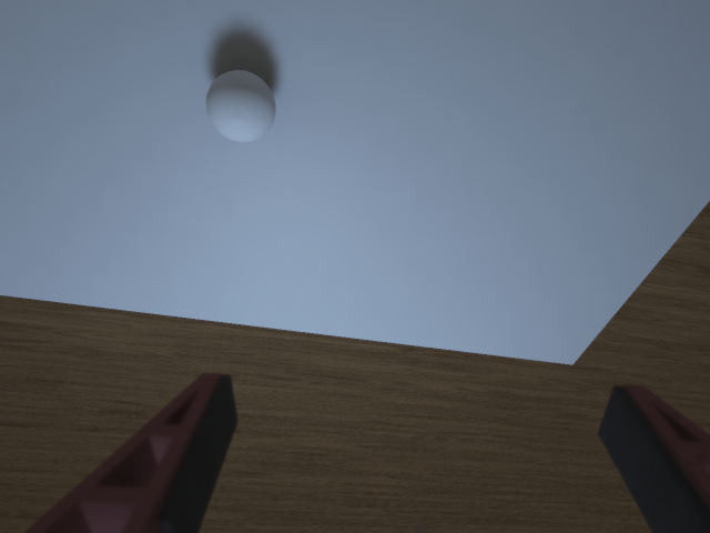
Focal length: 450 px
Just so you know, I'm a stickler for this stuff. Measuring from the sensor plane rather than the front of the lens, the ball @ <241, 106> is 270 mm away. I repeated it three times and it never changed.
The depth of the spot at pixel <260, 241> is 382 mm.
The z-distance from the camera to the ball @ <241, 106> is 270 mm.
